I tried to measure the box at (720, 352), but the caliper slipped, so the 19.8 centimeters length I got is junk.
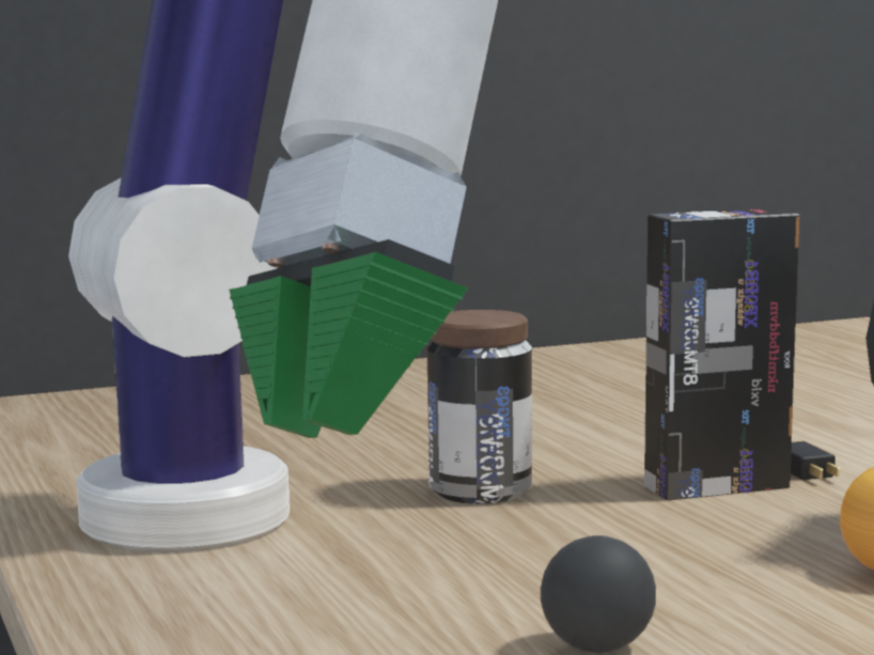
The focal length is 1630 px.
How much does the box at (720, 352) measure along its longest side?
Approximately 18.4 centimeters.
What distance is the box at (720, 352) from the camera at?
Roughly 103.9 centimeters.
